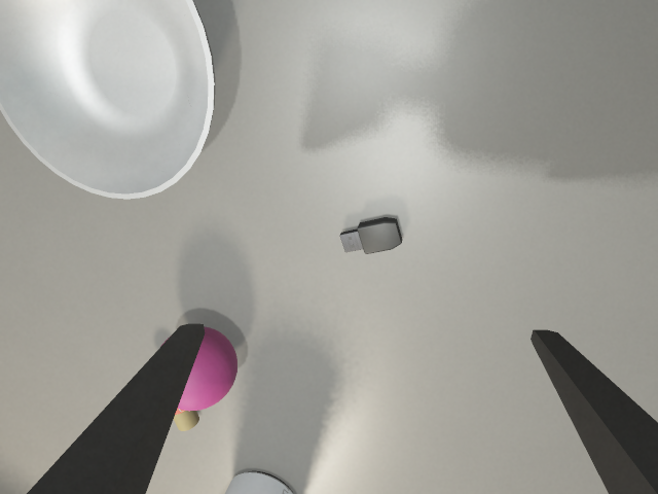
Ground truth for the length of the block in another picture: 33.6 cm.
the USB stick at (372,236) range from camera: 24.8 cm
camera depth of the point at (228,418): 36 cm
